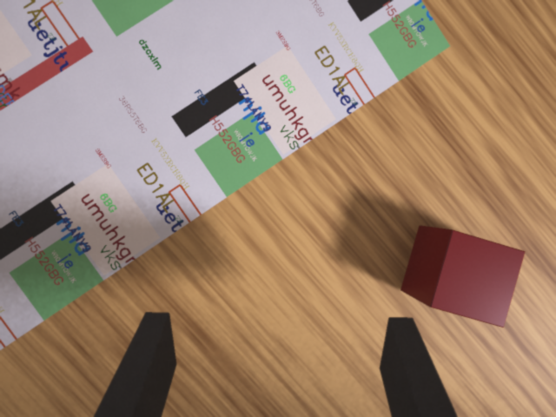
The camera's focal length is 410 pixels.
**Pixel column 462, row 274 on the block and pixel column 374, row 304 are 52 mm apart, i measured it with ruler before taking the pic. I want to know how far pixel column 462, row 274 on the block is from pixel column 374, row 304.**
52 mm

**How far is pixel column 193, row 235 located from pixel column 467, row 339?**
160 mm

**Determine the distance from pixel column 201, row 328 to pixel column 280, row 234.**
64 mm

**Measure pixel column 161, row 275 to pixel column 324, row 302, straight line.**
87 mm

